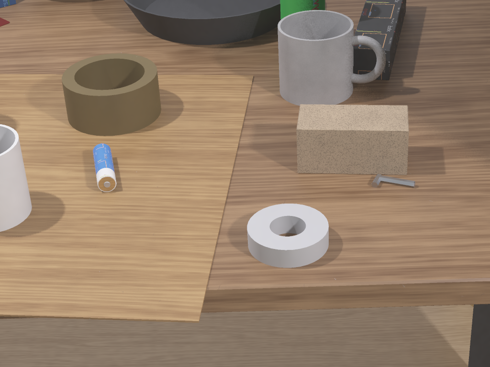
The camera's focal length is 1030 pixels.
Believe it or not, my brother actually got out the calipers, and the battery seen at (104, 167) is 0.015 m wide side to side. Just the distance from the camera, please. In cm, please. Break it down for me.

Real size ≈ 1.5 cm (from the question)
Opposite edges: (95, 169), (113, 166)
Size in the image = √((113 - 95)² + (169 - 166)²) = 18 px
Distance = focal length × real size / size in the image = 1030 × 1.5 / 18 = 85.8 cm
